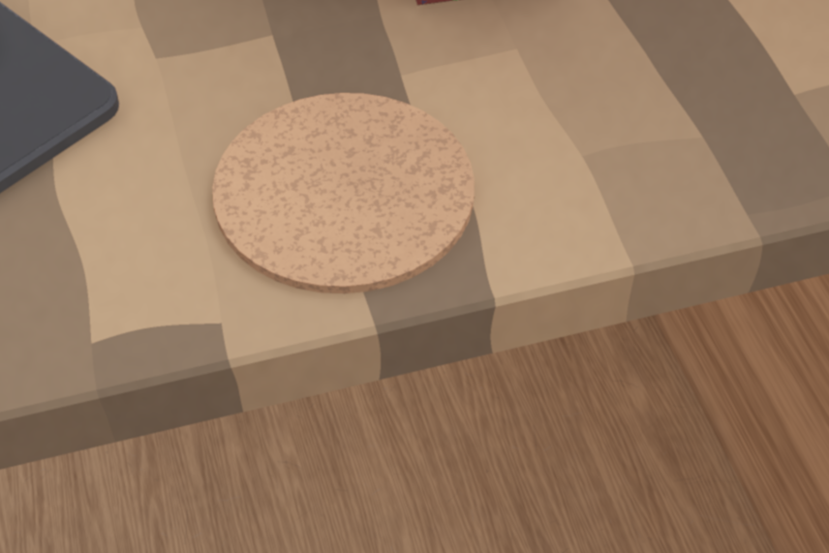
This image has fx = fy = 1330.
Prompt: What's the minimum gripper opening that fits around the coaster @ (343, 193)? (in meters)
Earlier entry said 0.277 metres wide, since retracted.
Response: 0.089 metres

